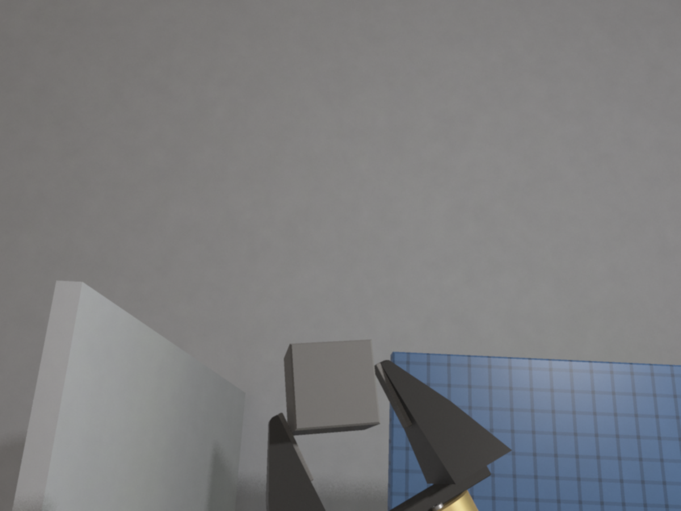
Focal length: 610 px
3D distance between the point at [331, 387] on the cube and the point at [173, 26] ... 166.2 centimetres
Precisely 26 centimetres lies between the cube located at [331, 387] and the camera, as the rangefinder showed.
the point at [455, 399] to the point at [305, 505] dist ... 42.6 centimetres
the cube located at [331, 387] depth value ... 26 centimetres
